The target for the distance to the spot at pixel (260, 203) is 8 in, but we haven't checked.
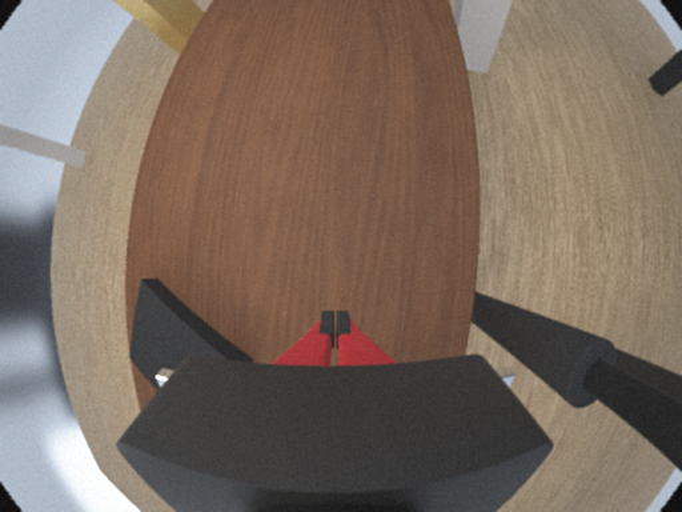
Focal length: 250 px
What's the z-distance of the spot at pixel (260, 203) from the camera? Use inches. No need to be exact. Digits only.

11

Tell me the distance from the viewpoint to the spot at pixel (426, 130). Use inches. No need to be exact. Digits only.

9

